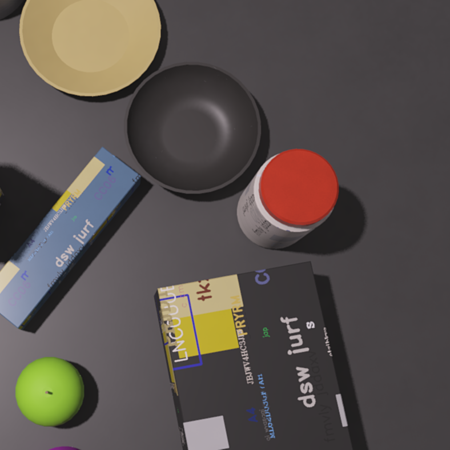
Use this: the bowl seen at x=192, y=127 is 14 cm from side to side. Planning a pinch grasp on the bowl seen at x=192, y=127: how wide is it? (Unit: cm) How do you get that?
True size ≈ 14.0 cm (your figure)
So the width is 14.0 cm.
